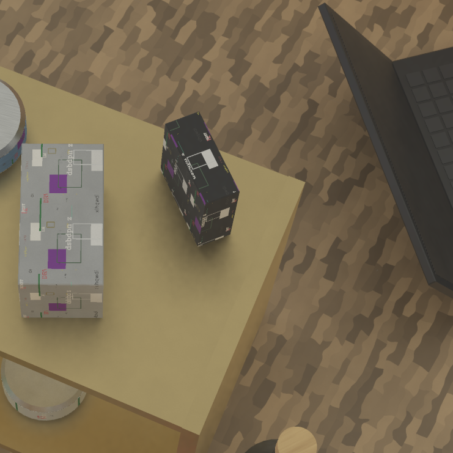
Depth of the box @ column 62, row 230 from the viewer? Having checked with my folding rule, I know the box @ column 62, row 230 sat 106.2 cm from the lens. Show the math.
Distance ~ 106.2 cm (as stated)
No estimate is needed, so the answer is 106.2 cm.
